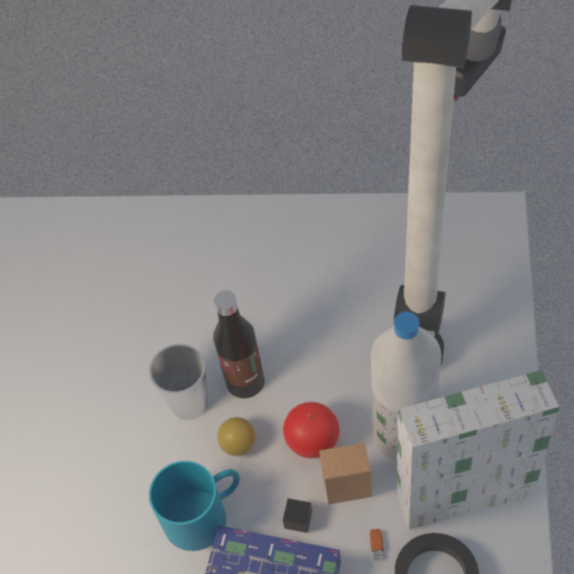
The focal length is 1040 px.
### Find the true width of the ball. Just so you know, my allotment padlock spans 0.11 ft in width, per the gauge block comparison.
0.2 ft.

